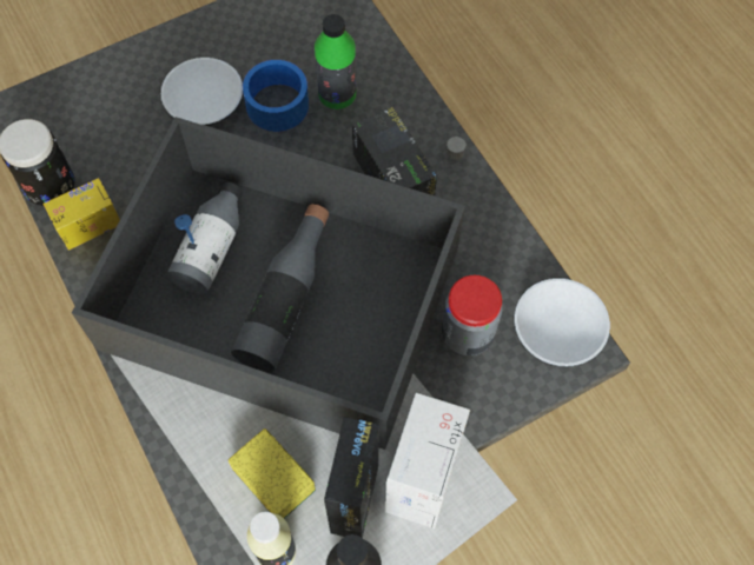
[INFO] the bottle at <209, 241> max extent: 6 inches.
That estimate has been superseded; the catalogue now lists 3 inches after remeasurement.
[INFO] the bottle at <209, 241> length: 3 inches.
